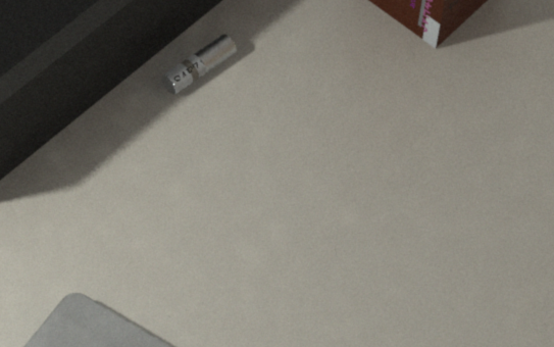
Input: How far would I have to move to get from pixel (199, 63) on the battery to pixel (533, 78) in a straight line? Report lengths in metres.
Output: They're about 0.21 metres apart.
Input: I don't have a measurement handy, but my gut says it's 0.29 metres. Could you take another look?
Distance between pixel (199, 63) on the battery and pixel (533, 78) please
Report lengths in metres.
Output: About 0.21 metres apart.
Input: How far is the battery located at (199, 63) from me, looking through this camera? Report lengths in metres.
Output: That's 1.39 metres.
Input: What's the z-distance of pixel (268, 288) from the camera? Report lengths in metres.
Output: Around 1.32 metres.
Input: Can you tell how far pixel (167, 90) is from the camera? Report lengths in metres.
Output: The camera is 1.39 metres from pixel (167, 90).
